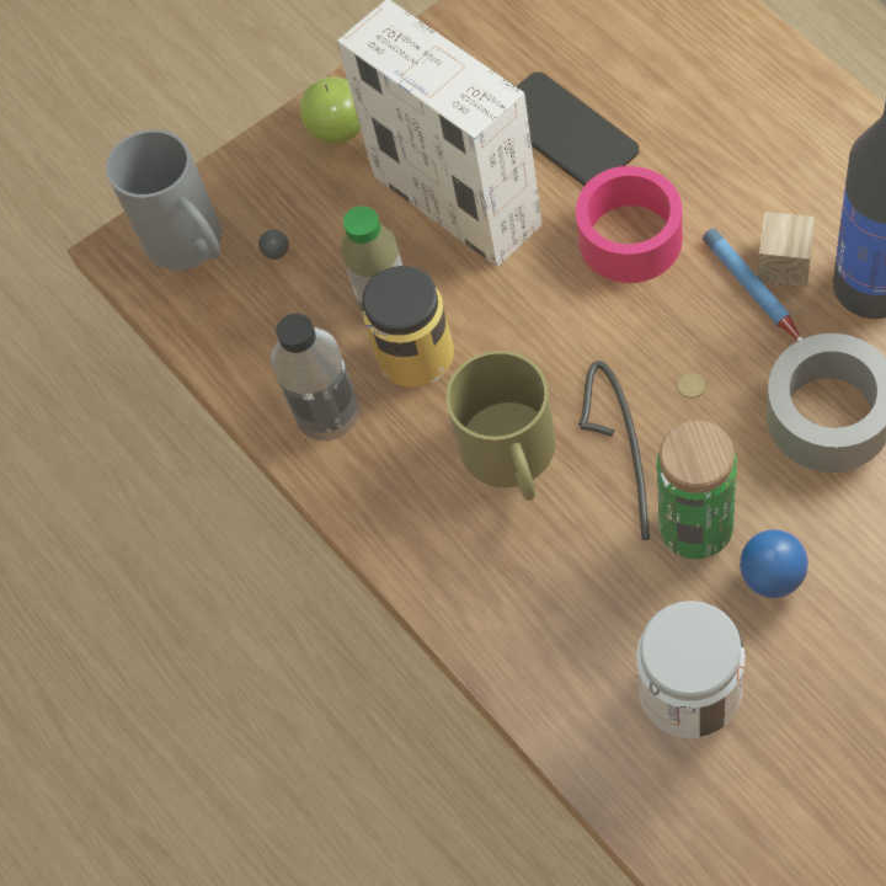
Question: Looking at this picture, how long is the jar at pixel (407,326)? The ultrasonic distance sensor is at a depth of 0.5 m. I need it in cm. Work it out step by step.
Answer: Distance ≈ 149.4 cm
Edge pixels: (392, 267), (421, 385)
Size in the image = √((421 − 392)² + (385 − 267)²) = 122 px
Focal length ≈ 1720 px
Physical size = distance × size in the image ÷ focal length = 149.4 × 122 ÷ 1720 = 10.6 cm
